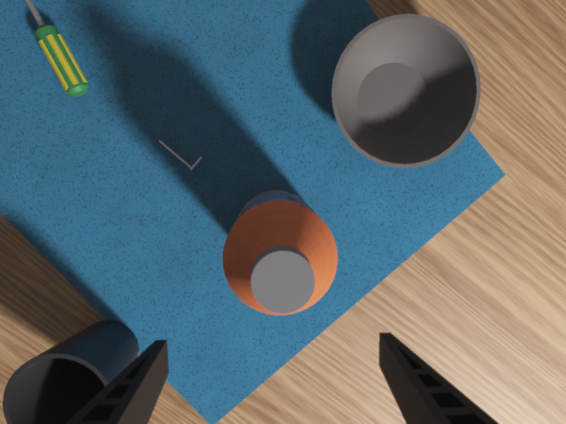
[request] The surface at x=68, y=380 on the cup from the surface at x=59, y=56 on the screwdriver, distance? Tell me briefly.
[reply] About 24.8cm.
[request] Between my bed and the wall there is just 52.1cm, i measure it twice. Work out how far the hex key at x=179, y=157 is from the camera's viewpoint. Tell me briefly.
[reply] I'd say 33.8cm.
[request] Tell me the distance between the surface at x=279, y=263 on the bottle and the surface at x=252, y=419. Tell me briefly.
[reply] Straight line: 23.8cm.
